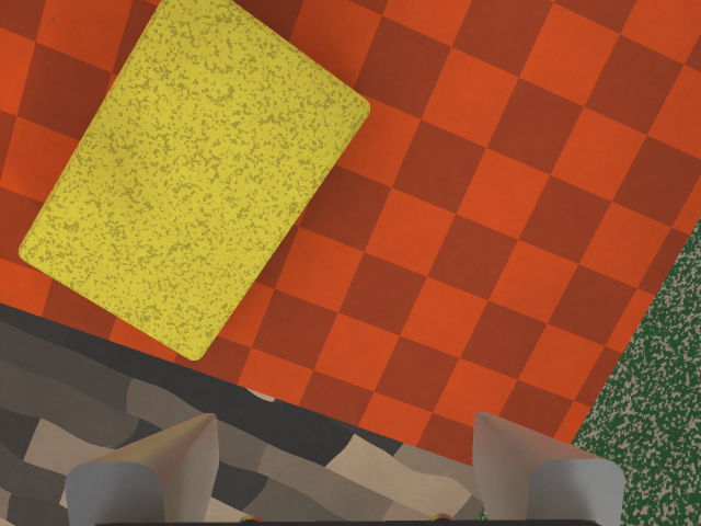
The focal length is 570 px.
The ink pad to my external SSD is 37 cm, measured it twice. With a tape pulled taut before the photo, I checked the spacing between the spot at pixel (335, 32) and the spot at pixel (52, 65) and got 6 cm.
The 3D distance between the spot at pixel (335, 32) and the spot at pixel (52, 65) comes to 6 cm.
